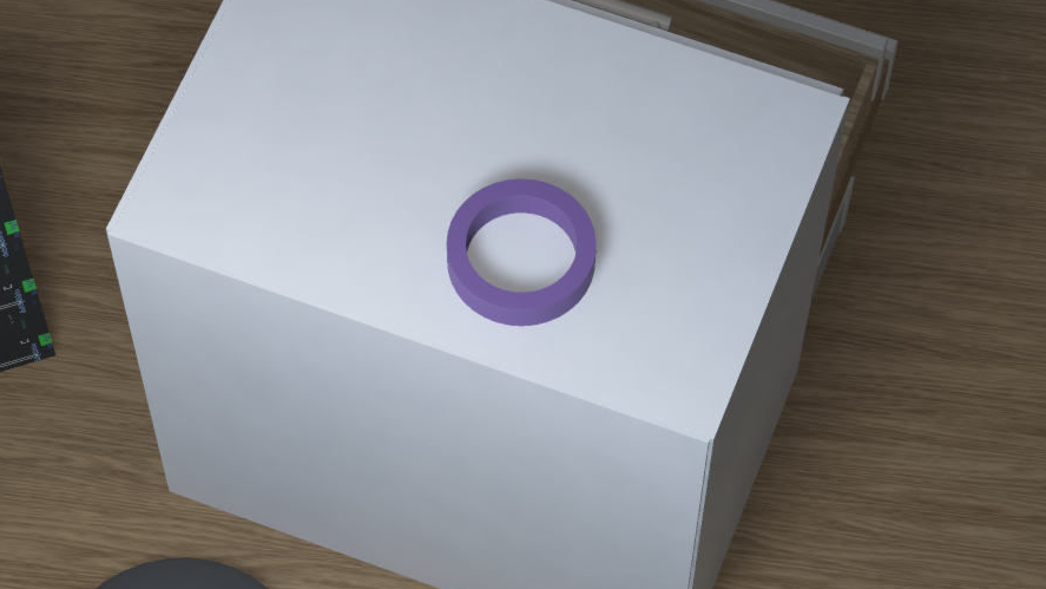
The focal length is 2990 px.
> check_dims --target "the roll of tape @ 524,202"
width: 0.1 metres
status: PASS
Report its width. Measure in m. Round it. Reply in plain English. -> The span of the roll of tape @ 524,202 from edge to edge is 0.1 metres.
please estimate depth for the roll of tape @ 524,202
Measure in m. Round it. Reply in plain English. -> Relative to the camera, the roll of tape @ 524,202 sits at a depth of 2.1 metres.
